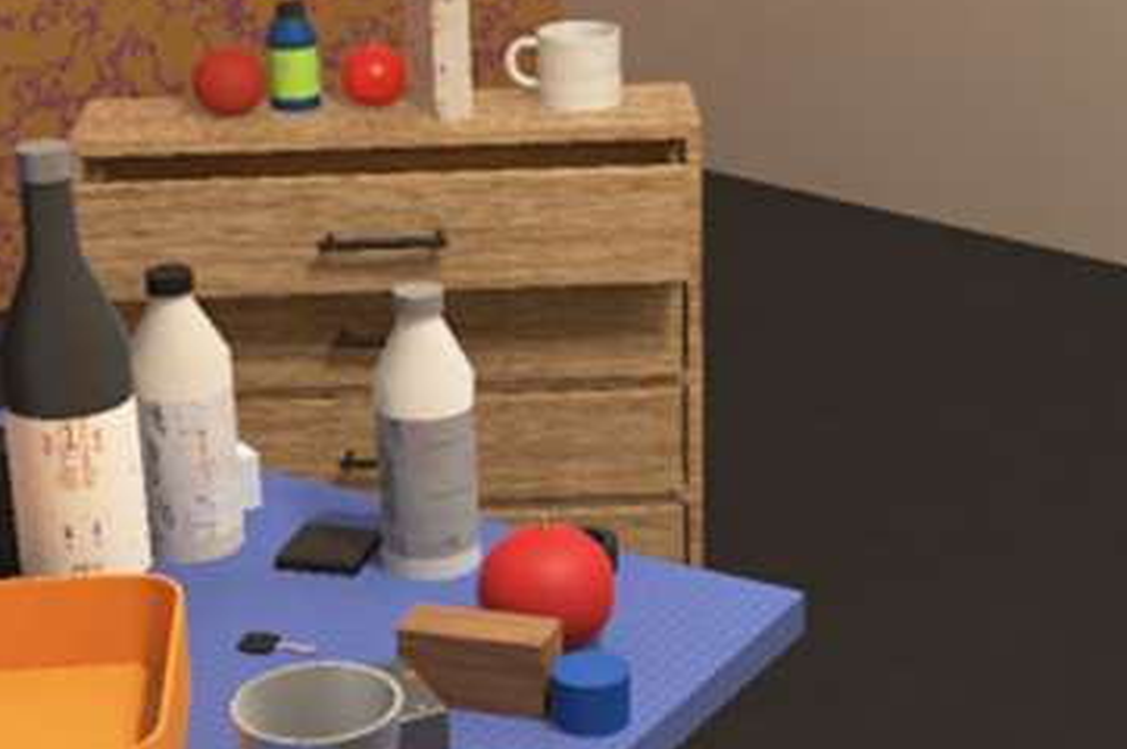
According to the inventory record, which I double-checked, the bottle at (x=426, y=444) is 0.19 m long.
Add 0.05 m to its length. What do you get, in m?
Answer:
That would be 0.24 m.
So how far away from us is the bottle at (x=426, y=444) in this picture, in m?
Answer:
The camera is 1.56 m from the bottle at (x=426, y=444).
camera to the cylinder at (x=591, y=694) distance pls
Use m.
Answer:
It's 1.39 m away.
